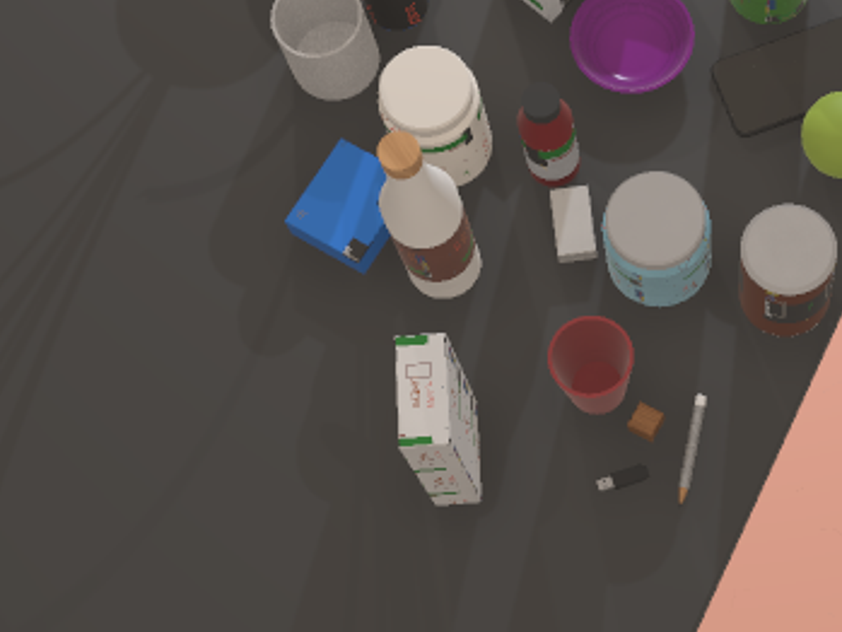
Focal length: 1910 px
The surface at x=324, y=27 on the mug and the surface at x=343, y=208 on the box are 0.18m apart.
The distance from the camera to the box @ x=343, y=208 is 1.55m.
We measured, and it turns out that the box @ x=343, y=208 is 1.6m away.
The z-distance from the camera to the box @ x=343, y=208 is 1.6m.
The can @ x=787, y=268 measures 0.07m across.
